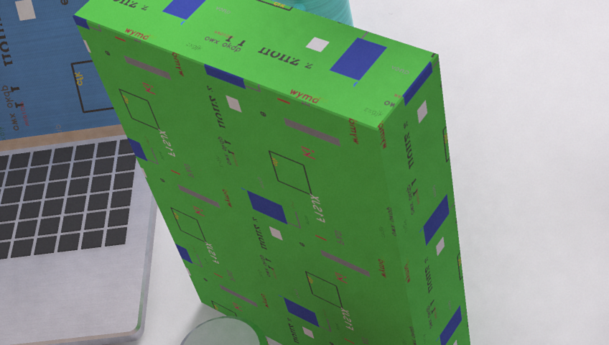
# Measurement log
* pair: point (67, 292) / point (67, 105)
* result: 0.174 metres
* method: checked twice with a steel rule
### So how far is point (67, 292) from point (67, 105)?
0.174 metres.

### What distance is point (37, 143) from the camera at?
0.878 metres.

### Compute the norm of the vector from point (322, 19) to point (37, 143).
0.437 metres.

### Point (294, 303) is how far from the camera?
0.654 metres.

